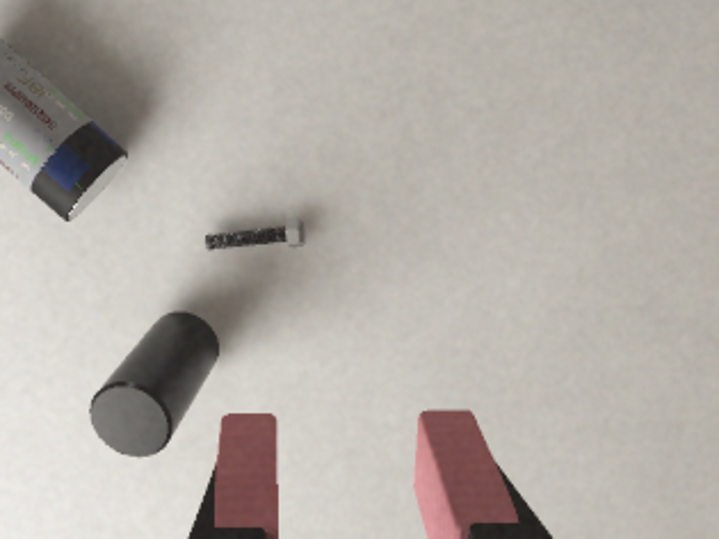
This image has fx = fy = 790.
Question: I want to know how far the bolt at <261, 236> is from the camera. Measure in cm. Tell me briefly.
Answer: 28.8 centimeters.

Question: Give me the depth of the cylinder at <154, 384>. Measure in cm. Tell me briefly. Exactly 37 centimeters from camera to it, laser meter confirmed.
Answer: 37 centimeters from the camera.

